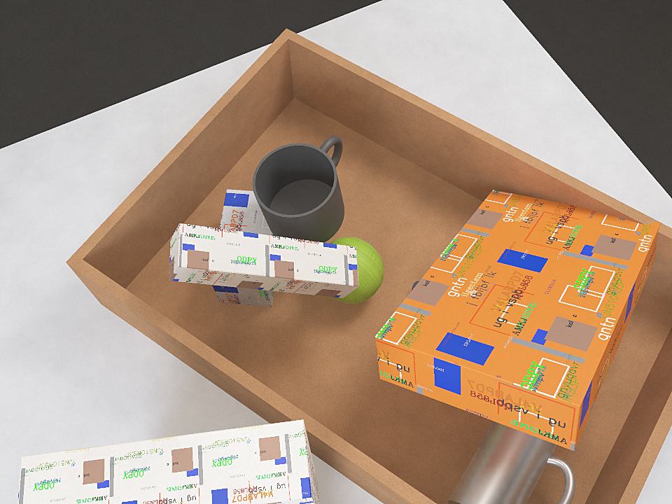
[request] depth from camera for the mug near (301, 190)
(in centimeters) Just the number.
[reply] 81.1
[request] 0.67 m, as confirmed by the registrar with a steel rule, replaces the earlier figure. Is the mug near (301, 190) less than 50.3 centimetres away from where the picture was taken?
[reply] No.
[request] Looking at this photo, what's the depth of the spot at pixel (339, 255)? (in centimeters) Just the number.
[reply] 60
